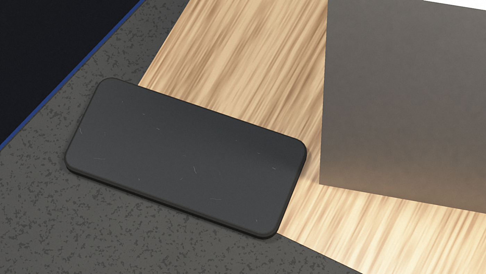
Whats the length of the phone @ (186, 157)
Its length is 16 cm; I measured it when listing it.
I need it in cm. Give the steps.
Real size ≈ 16.0 cm (as stated)
So the length is 16.0 cm.
